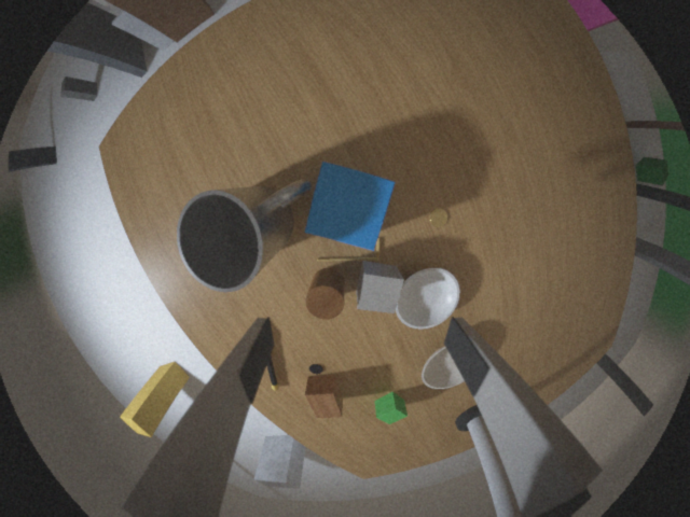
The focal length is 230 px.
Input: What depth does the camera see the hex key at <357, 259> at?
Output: Its depth is about 23.9 cm.
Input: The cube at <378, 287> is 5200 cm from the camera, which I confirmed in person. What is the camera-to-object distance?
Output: 5200 cm can't be right. It looks like about 21.1 cm.
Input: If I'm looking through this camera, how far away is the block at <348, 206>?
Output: 16.8 cm or so.
